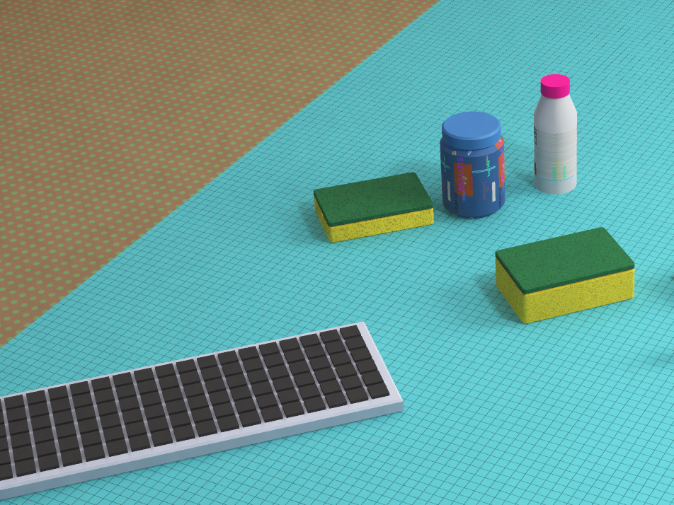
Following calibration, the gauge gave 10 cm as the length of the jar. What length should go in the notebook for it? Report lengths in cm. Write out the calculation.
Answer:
True span ≈ 10.0 cm (from the question)
So the length is 10.0 cm.
